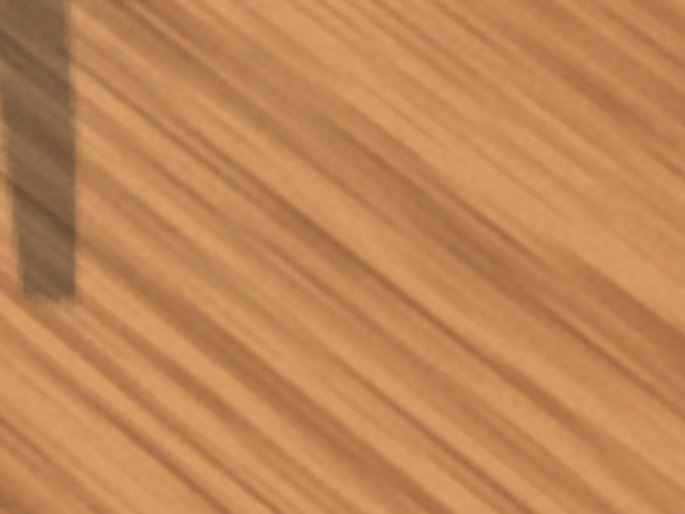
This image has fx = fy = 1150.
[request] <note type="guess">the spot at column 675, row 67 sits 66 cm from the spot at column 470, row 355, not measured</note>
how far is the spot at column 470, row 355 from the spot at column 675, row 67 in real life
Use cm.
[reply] 4.6 centimeters
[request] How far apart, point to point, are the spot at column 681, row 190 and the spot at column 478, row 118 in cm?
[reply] 2.8 centimeters
